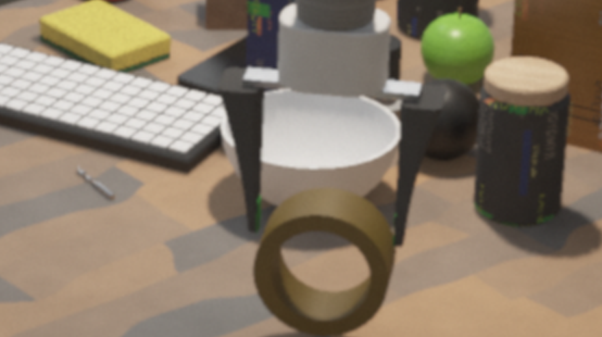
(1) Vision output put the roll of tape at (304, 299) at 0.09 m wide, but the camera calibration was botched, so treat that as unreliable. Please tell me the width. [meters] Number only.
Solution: 0.1
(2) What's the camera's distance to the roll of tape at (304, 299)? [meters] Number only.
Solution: 1.92
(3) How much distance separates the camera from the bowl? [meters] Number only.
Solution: 2.2
